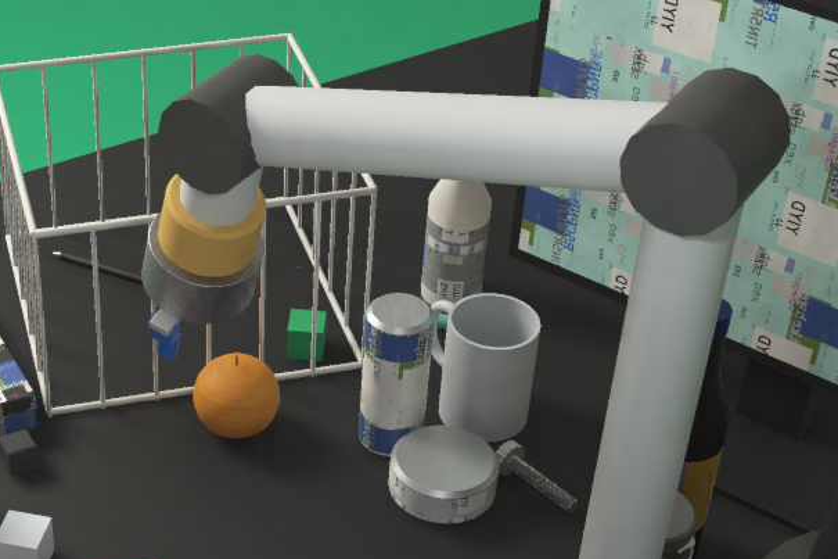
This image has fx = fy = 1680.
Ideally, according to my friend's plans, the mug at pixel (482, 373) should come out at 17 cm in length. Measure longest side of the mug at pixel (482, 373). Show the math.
Depth ≈ 138.5 cm
Endpoints: (485, 294), (485, 440)
Size in the image = 440 - 294 = 146 px
True size = depth * size in the image / focal length = 138.5 * 146 / 1680 = 12.0 cm
